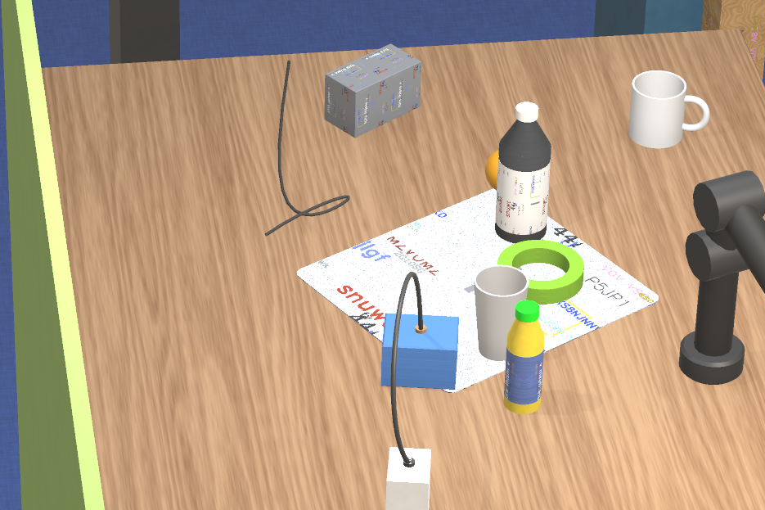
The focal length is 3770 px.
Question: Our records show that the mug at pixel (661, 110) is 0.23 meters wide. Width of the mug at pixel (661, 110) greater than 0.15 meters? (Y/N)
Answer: Y

